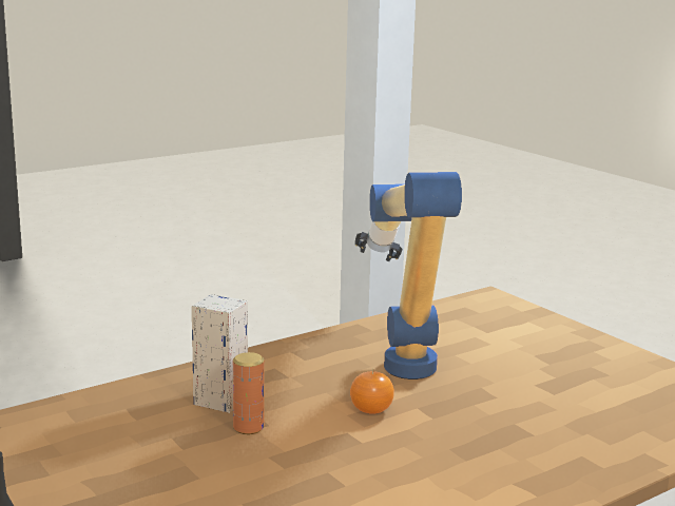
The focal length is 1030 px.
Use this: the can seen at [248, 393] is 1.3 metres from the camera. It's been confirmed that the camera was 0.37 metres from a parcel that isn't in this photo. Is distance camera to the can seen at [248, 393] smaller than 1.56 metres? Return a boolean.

true

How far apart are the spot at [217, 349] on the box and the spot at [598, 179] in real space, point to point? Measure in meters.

3.69 metres

